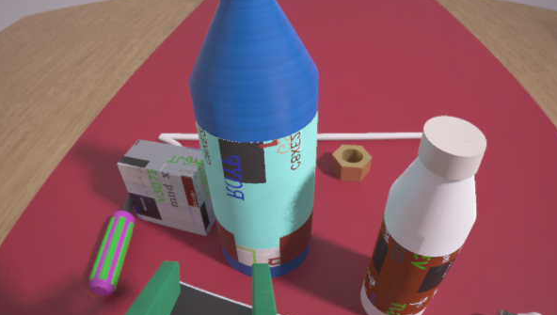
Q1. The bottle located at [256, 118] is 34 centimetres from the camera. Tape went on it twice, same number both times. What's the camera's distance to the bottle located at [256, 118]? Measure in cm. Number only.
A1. 34

